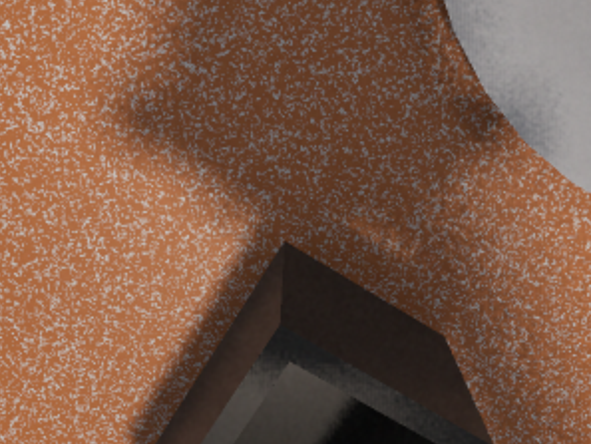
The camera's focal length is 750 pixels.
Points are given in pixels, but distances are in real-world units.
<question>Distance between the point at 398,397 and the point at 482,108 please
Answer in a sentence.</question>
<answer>Measured in 3D, the distance from the point at 398,397 to the point at 482,108 is 10.2 cm.</answer>
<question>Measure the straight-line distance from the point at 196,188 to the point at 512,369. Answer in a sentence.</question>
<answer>Going straight from the point at 196,188 to the point at 512,369 covers 12.8 cm.</answer>
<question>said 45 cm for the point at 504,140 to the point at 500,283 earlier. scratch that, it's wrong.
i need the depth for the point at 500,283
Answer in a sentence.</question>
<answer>The point at 500,283 is at a depth of 25.7 cm.</answer>
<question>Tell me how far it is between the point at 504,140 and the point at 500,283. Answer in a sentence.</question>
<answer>The 3D distance between the point at 504,140 and the point at 500,283 comes to 4.9 cm.</answer>
